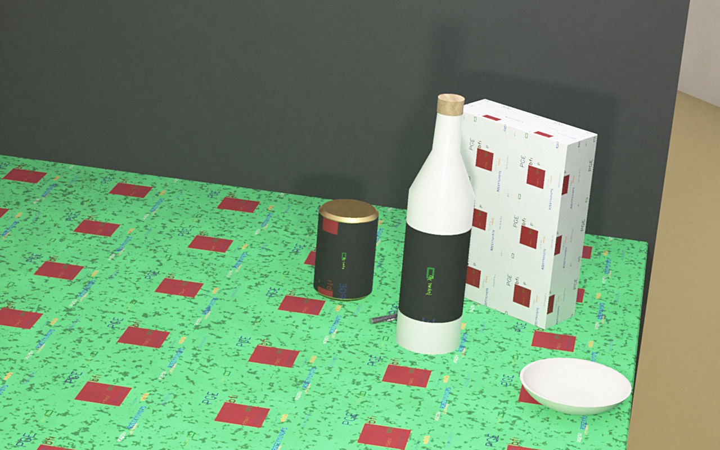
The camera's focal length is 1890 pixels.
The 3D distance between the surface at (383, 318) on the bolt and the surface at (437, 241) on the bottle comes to 0.16 m.
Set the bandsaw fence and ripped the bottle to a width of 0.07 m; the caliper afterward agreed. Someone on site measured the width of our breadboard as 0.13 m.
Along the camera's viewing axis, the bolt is 2.12 m out.
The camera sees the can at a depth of 2.15 m.
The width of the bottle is 0.07 m.
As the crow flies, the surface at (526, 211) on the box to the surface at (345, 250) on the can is 0.21 m.
